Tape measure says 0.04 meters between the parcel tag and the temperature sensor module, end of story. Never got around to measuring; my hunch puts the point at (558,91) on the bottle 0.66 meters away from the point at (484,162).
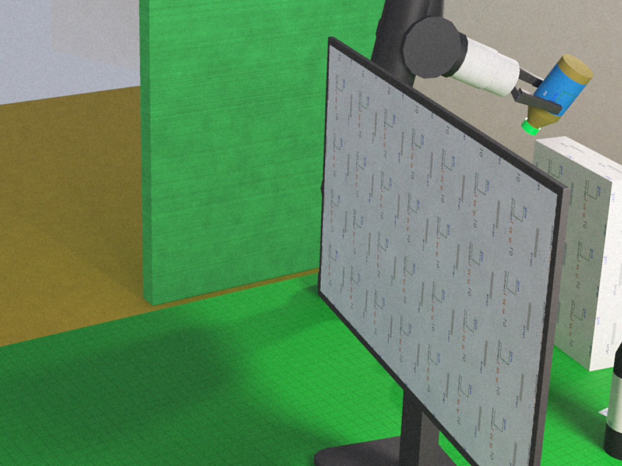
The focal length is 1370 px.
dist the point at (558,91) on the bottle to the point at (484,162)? 0.86 meters
